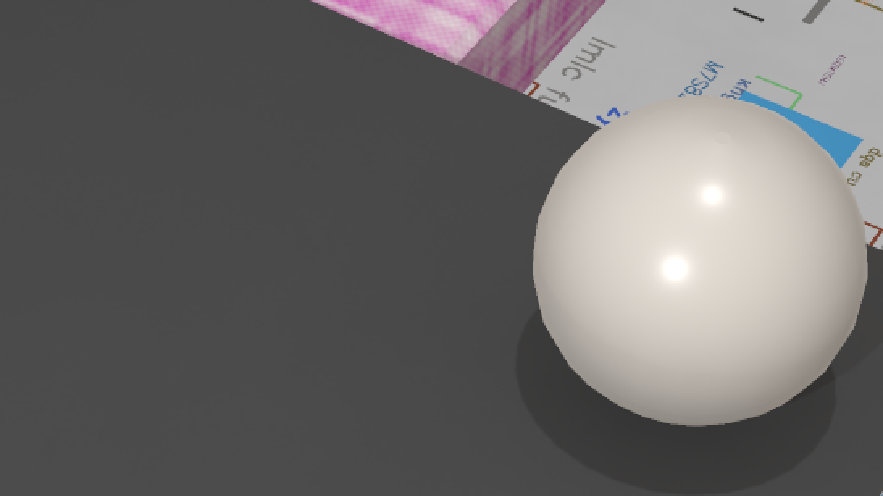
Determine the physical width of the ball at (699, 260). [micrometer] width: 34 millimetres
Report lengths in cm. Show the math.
True size ≈ 3.4 cm (given)
Answer: 3.4 cm
